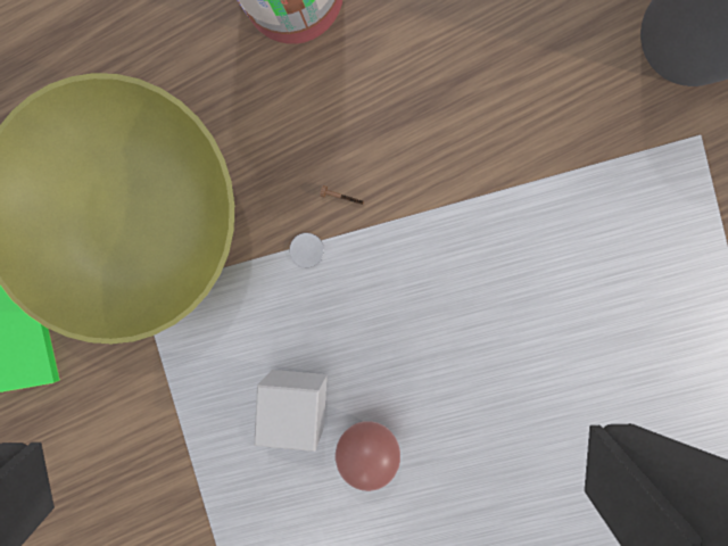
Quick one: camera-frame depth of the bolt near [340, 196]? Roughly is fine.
12in

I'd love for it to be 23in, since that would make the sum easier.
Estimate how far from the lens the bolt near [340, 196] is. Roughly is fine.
12in

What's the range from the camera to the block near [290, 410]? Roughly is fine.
11in

